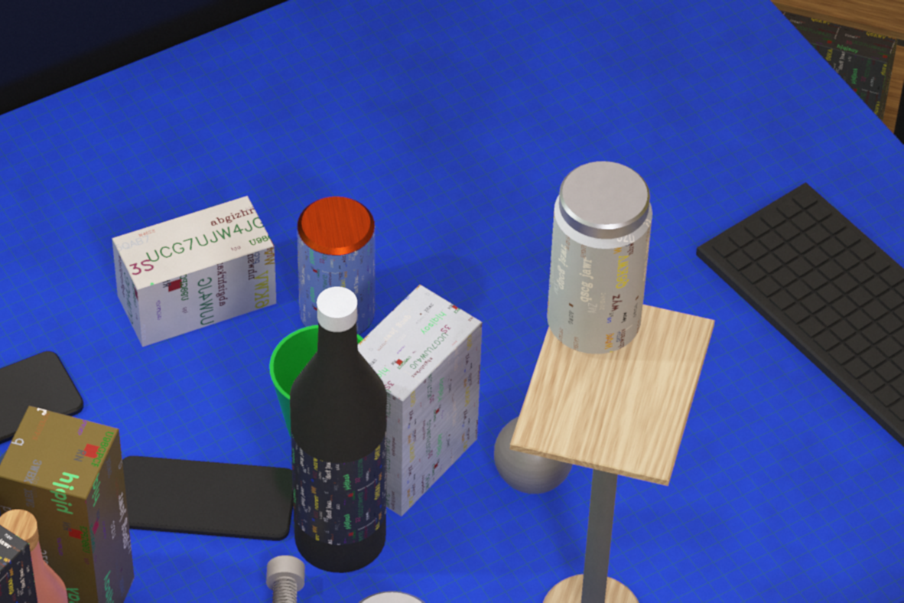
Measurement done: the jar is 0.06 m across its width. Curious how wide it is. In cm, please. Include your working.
Real span: about 6.0 cm (given)
There's nothing to calculate: the width is 6.0 cm.
